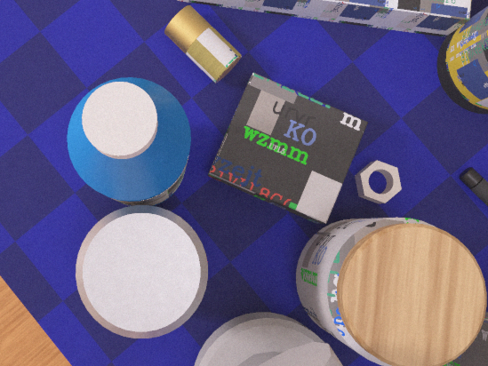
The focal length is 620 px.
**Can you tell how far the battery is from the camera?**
41.6cm

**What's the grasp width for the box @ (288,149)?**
8.2cm

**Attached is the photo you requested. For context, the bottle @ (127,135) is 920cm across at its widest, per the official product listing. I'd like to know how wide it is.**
It looks closer to 5.9cm, so I'd double-check that 920cm.

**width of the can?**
6.5cm

